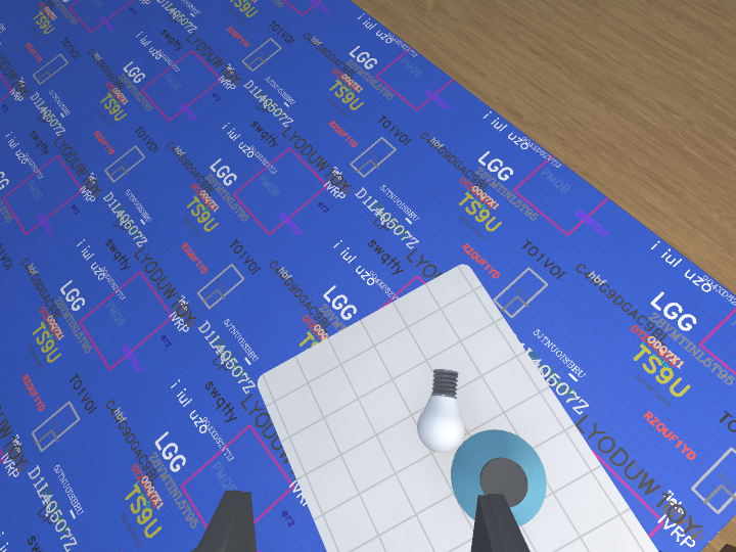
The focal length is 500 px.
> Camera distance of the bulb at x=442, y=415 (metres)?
0.463m.
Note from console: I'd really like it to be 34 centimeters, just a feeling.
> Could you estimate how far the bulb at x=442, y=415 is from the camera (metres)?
That's 0.463m.
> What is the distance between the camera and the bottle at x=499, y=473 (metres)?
Somewhere near 0.325m.
